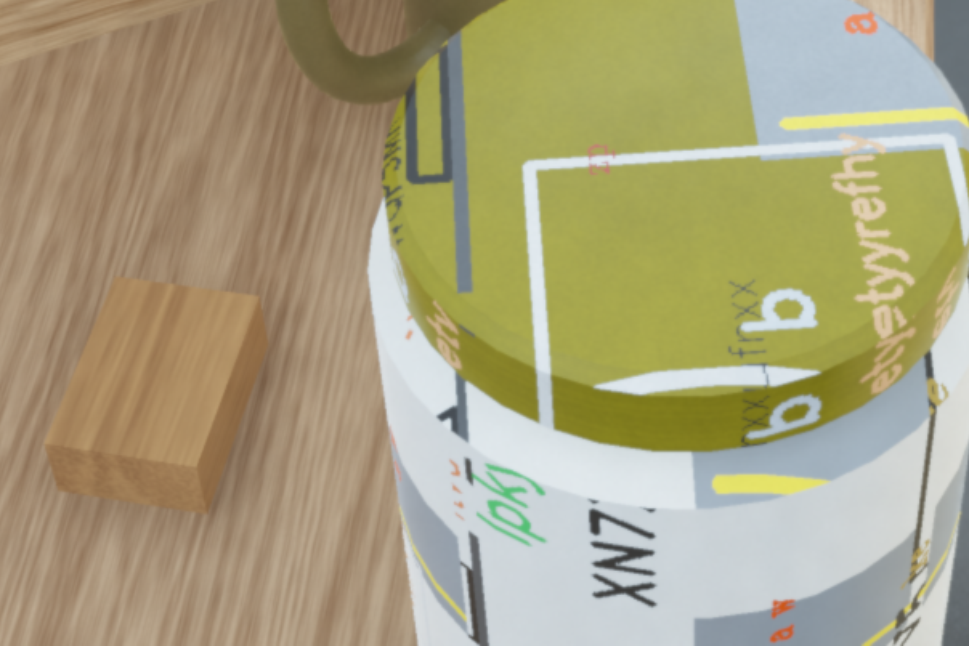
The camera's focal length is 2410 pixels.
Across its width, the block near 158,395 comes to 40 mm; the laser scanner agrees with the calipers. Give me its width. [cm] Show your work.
Physical size ≈ 4.0 cm, as given
No estimate is needed, so the answer is 4.0 cm.
